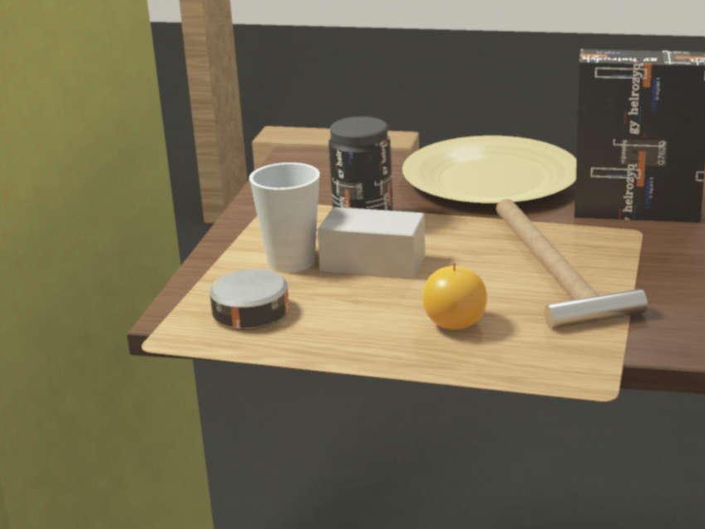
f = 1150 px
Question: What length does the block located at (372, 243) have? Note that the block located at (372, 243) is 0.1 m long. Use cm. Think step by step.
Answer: Physical size = 10.0 cm (from the question)
Answer: 10.0 cm
